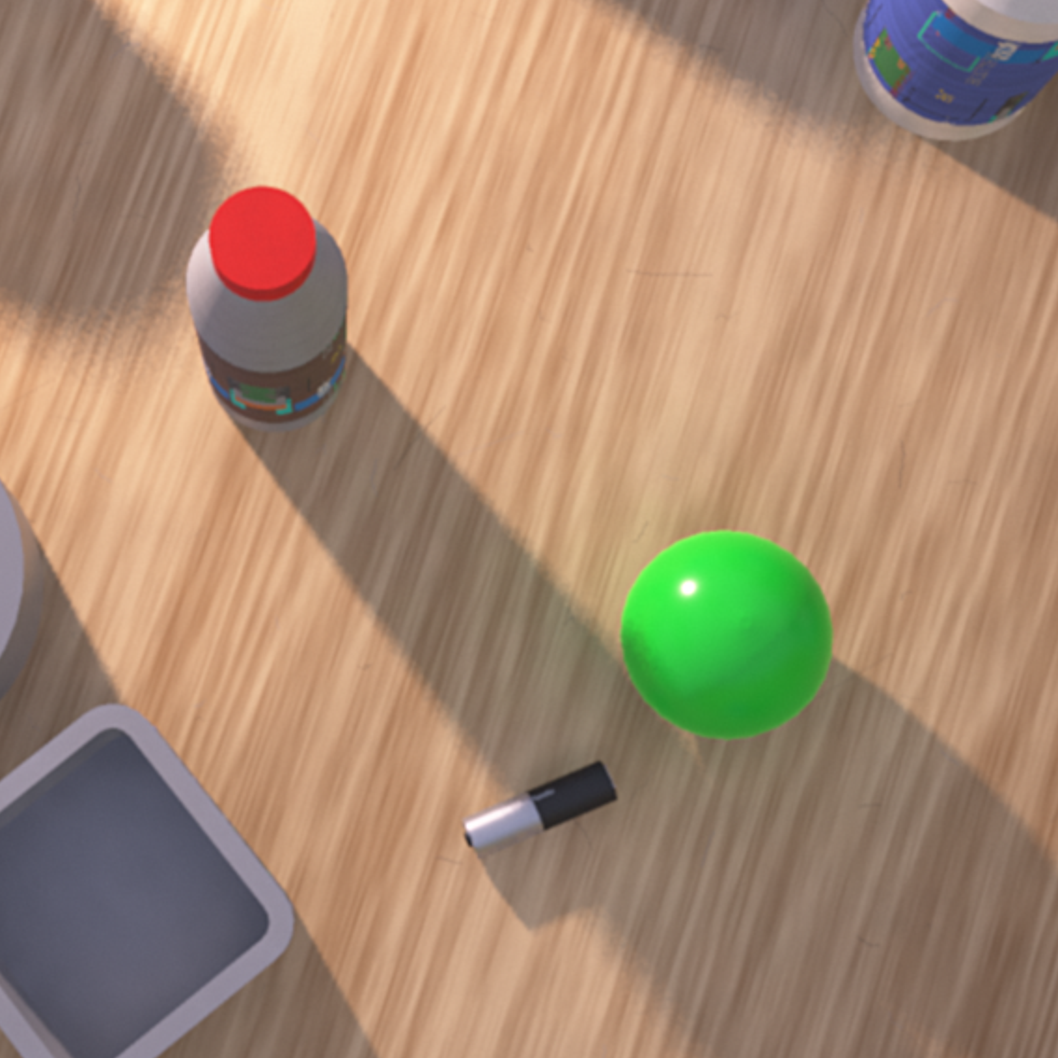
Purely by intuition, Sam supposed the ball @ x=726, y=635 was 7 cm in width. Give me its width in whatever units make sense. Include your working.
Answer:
Depth ≈ 68.2 cm
Opposite edges: (653, 561), (801, 708)
Size in the image = √((801 - 653)² + (708 - 561)²) = 209 px
Focal length ≈ 2180 px
Actual size = depth · size in the image / focal length = 68.2 · 209 / 2180 = 6.5 cm
